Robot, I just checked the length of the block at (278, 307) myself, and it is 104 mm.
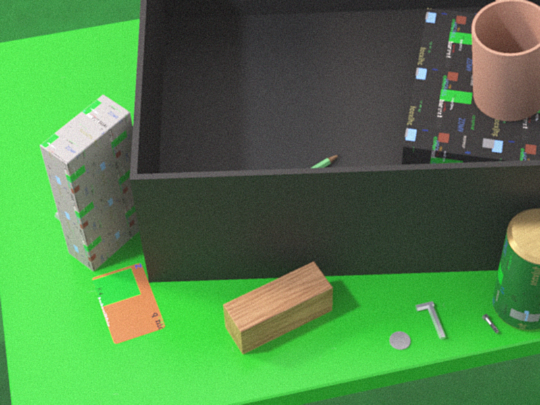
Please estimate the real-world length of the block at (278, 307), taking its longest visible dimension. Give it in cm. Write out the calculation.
Actual size ~ 10.4 cm (as stated)
Answer: 10.4 cm
